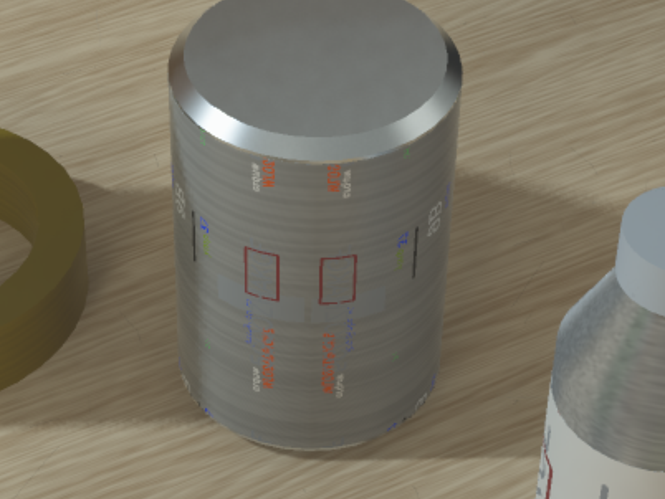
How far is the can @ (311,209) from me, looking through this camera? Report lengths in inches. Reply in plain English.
Maybe 20.5 inches.
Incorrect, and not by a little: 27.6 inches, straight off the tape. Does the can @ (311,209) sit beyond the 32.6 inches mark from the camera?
No.
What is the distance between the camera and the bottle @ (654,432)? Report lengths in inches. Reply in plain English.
The depth is 25.2 inches.
